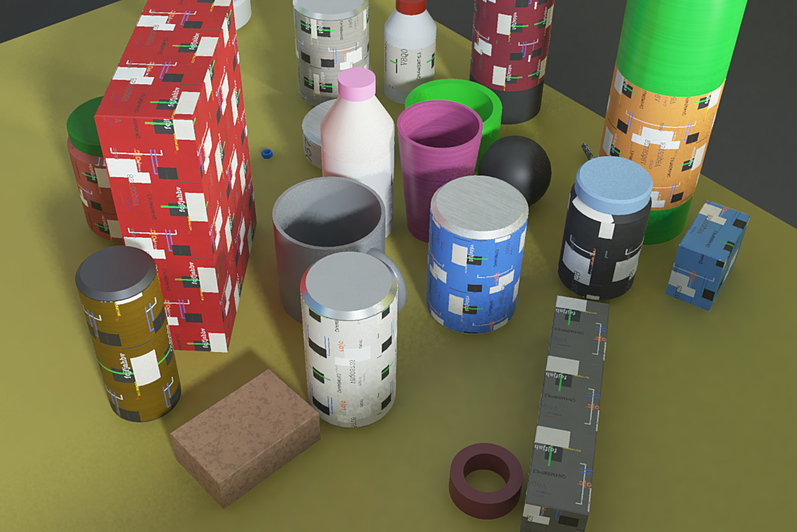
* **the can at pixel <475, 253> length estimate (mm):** 126
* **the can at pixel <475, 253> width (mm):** 71
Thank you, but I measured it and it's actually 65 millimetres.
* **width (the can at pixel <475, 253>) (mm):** 65
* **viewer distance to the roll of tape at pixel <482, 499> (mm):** 621
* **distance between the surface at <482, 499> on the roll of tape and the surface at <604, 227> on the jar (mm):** 217
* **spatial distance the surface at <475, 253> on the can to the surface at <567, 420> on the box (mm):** 128
